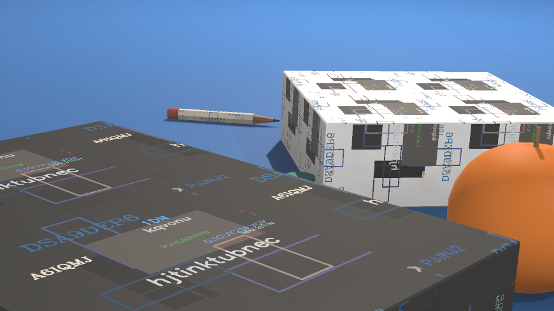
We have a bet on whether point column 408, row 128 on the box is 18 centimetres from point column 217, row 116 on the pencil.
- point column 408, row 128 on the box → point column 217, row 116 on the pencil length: 25 centimetres.
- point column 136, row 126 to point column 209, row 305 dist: 48 centimetres.
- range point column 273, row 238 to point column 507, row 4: 145 centimetres.
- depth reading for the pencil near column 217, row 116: 80 centimetres.
